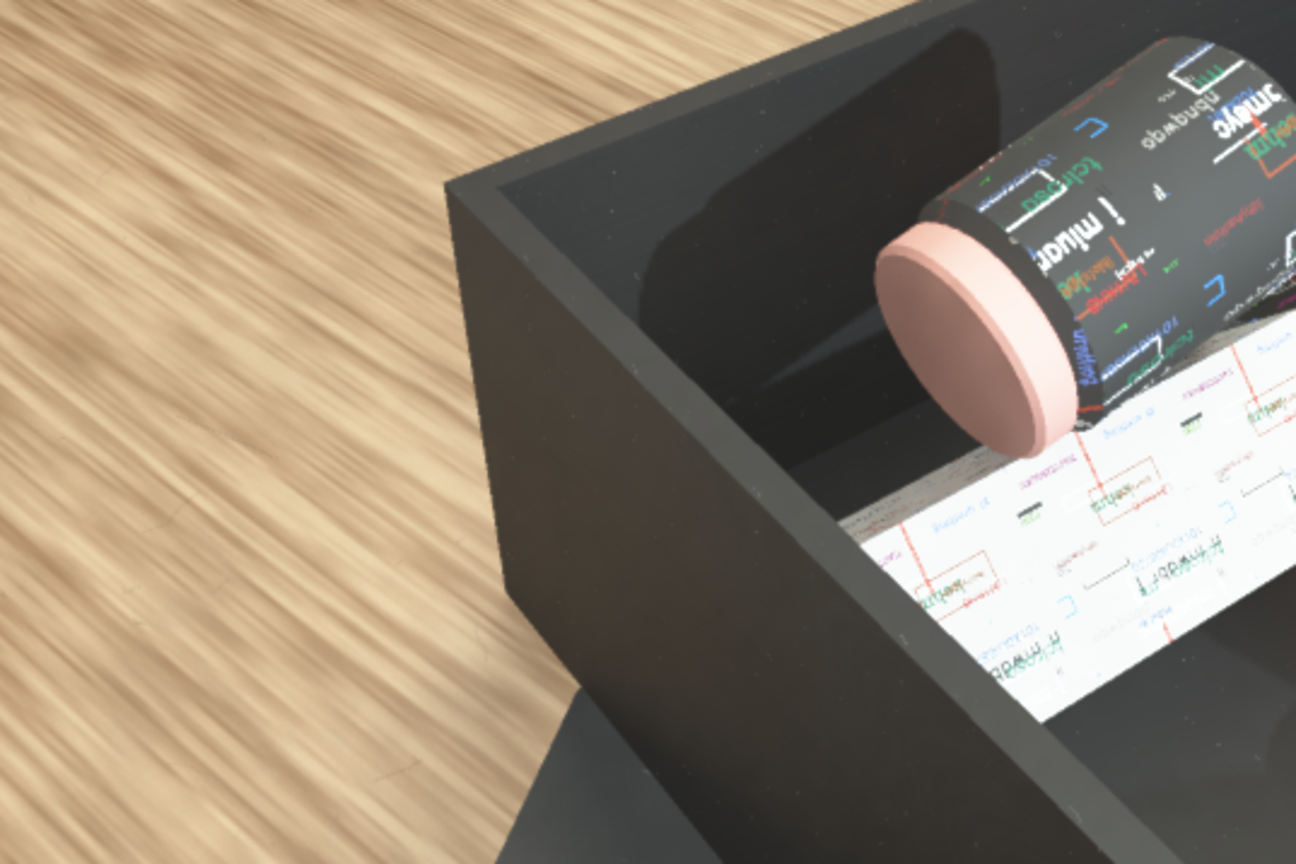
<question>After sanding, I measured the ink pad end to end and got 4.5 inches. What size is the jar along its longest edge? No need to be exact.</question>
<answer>5 inches</answer>
